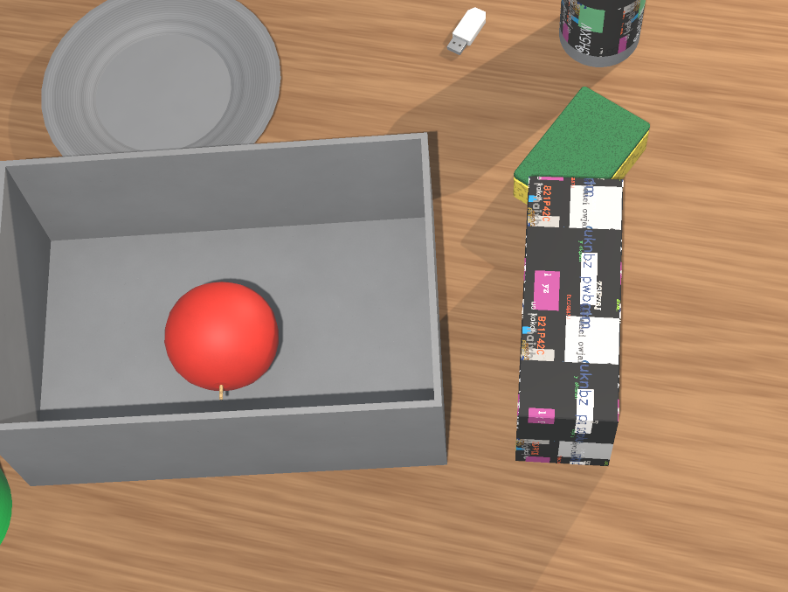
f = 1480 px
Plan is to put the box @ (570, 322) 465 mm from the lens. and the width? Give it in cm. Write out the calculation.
Depth ≈ 98.0 cm
Opposite edges: (521, 318), (619, 323)
Apparent span = sqrt((619 - 521)^2 + (323 - 318)^2) = 98 px
Physical span = depth * apparent span / focal length = 98.0 * 98 / 1480 = 6.5 cm
